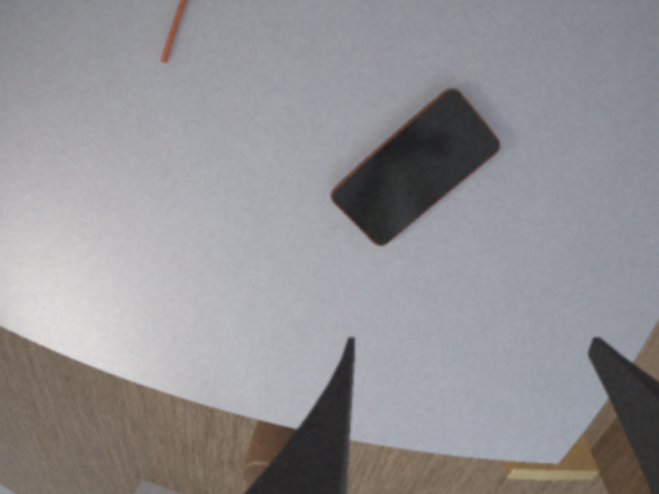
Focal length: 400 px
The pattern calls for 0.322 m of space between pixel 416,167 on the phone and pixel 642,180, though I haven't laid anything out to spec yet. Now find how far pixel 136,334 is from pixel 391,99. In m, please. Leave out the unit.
0.379
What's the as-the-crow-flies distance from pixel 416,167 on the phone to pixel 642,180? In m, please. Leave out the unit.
0.227
